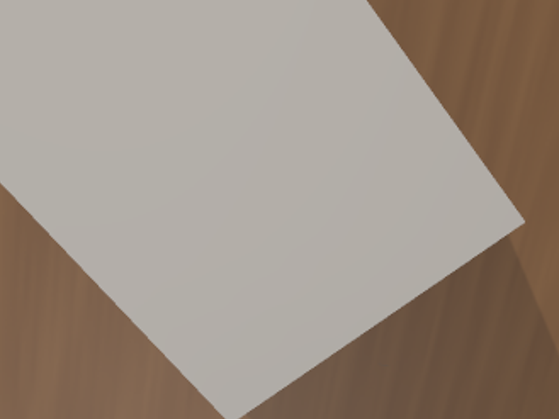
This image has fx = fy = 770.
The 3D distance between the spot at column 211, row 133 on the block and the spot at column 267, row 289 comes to 2.2 cm.
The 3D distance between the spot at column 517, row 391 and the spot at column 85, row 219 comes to 9.3 cm.
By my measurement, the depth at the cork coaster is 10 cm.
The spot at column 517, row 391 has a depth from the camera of 14.9 cm.
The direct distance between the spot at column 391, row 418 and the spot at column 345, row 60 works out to 8.6 cm.
